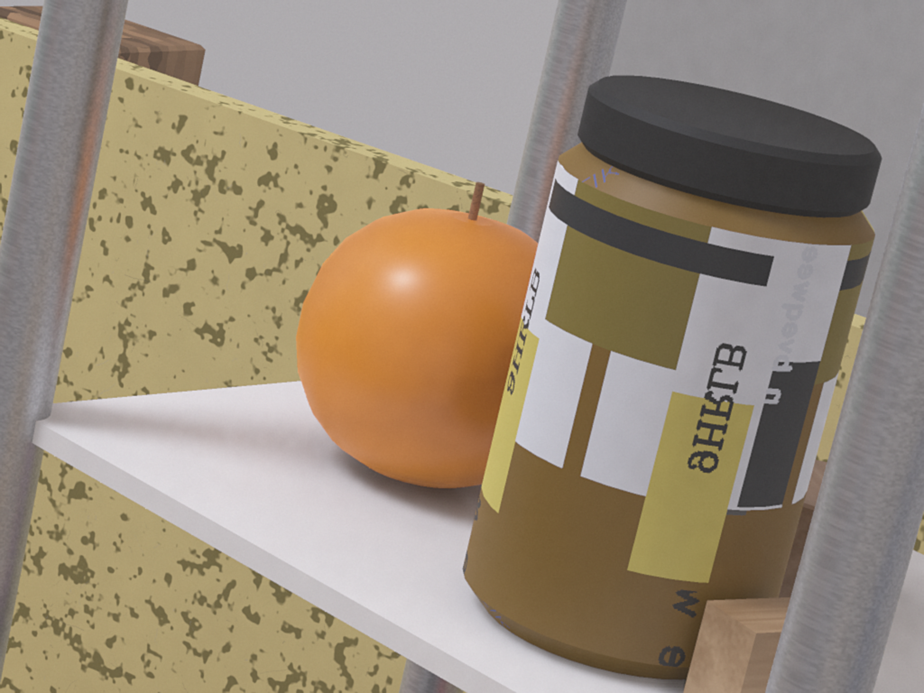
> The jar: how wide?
About 3 inches
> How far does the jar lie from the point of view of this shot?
About 24 inches
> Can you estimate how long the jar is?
About 6 inches
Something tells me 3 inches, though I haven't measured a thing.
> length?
About 6 inches
